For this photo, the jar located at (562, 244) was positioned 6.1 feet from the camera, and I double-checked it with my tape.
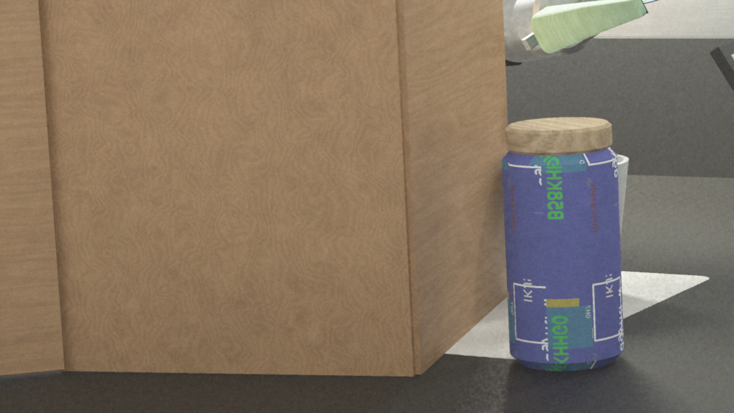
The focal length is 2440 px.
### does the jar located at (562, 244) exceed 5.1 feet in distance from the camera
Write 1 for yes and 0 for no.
1

